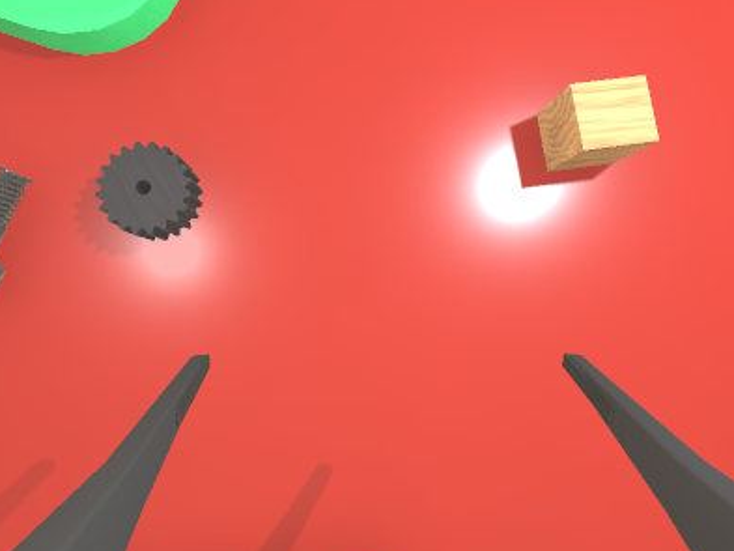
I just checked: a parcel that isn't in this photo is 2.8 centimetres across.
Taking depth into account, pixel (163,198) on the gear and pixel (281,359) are 9.2 centimetres apart.
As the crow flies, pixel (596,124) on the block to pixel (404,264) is 10.7 centimetres.
